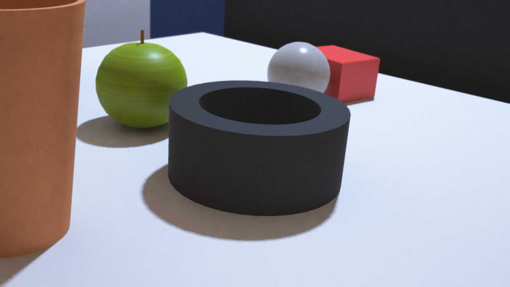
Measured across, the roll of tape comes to 105 millimetres.
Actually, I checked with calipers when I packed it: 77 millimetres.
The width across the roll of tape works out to 77 millimetres.
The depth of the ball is 357 millimetres.
